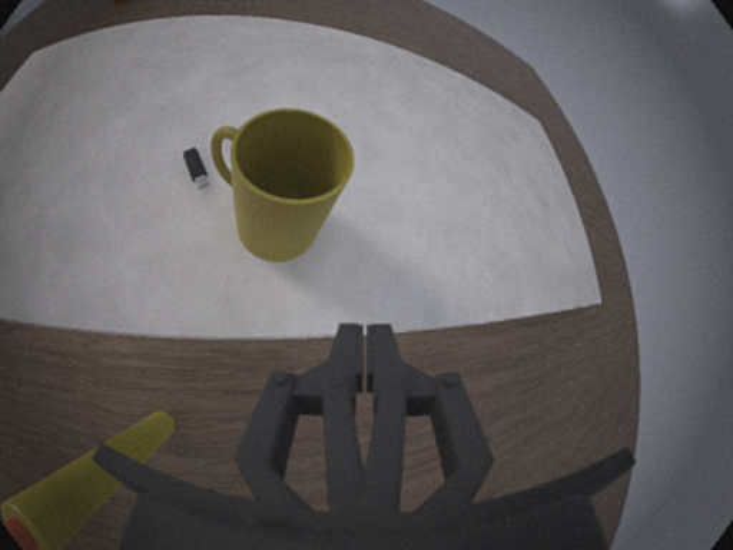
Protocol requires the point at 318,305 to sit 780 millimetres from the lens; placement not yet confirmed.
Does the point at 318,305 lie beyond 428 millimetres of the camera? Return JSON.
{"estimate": false}

